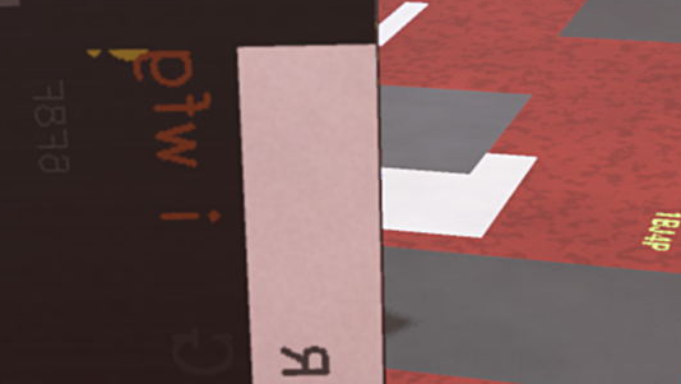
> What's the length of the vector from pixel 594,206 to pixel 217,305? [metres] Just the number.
0.337
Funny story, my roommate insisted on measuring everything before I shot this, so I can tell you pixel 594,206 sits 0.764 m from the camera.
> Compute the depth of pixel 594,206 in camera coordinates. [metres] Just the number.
0.764
